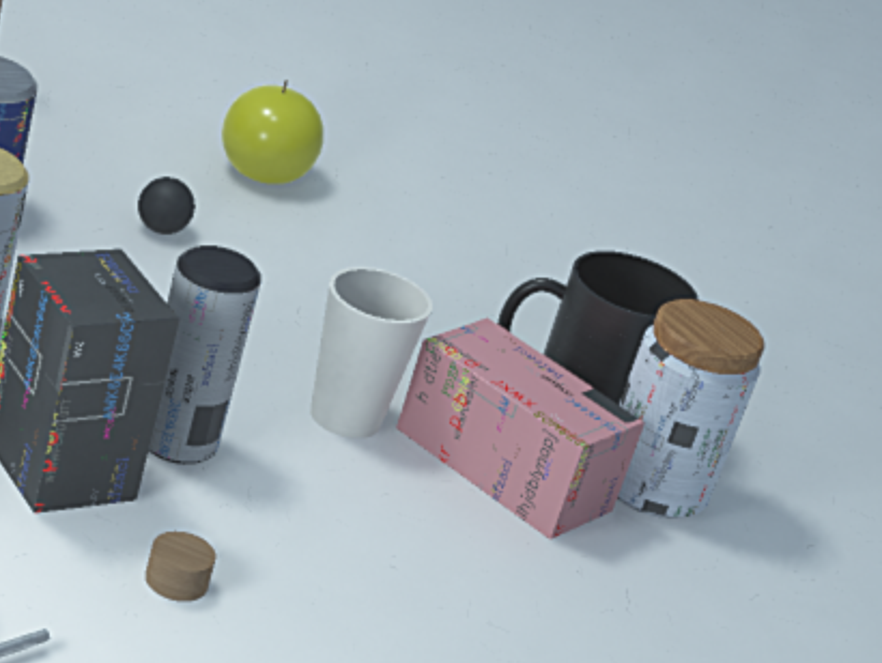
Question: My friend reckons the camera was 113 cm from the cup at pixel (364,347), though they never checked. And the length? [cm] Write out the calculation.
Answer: Depth: about 149.3 cm
Opposite edges: (356, 438), (384, 273)
Apparent size = sqrt((384 - 356)^2 + (438 - 273)^2) = 167 px
Focal length: about 2260 px
Actual size = depth * apparent size / focal length = 149.3 * 167 / 2260 = 11.0 cm
